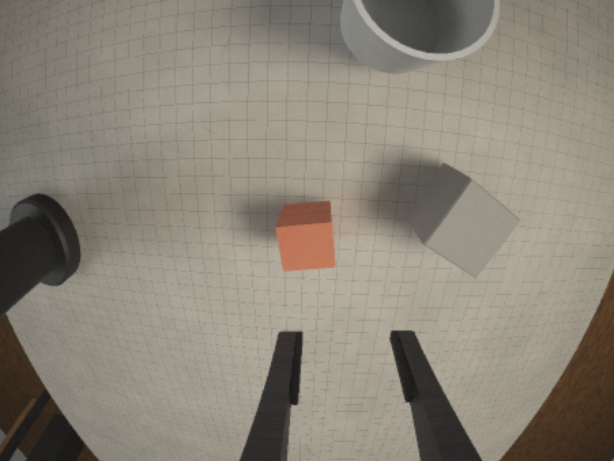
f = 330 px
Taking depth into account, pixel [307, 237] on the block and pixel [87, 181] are 19.1cm apart.
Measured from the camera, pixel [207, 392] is 31.2cm away.
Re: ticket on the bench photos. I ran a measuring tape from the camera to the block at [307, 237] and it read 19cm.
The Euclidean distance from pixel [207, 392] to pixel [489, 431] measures 36.8cm.
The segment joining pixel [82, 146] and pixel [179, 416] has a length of 32.2cm.
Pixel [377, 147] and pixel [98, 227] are 23.4cm apart.
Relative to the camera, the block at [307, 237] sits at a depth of 19cm.
